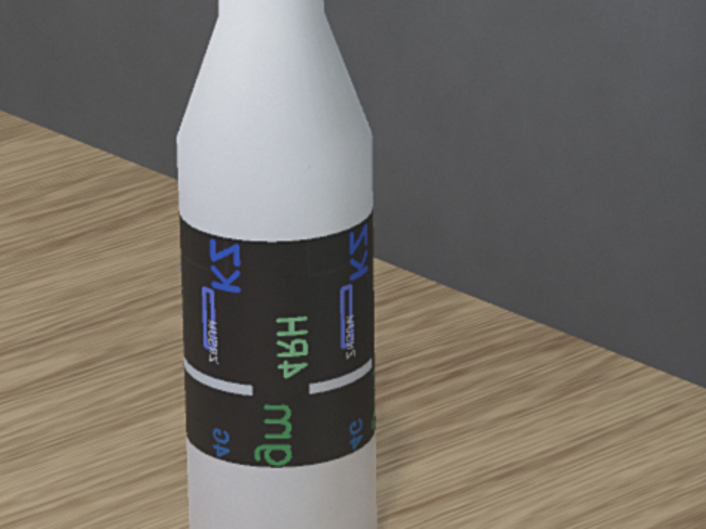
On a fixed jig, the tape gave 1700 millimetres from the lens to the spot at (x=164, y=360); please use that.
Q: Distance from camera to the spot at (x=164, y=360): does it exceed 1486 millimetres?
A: Yep
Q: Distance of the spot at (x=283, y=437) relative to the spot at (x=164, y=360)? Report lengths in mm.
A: 248
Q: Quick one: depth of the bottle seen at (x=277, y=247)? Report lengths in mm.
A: 1431
